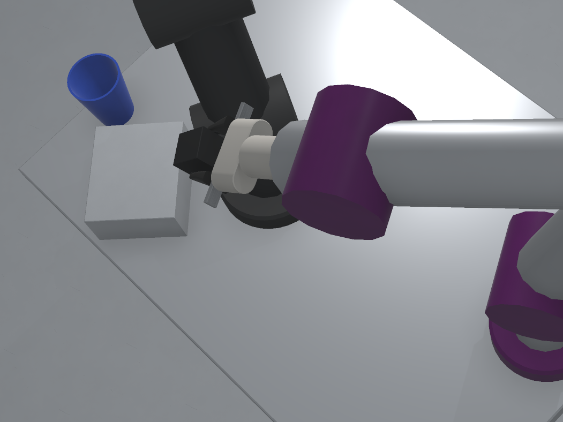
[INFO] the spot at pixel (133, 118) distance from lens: 6 ft.
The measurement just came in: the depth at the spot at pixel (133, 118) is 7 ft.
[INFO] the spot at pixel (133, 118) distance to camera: 7 ft.
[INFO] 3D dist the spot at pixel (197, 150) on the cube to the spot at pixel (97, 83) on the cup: 2 ft.
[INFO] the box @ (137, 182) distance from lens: 7 ft.
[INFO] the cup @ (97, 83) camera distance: 7 ft.
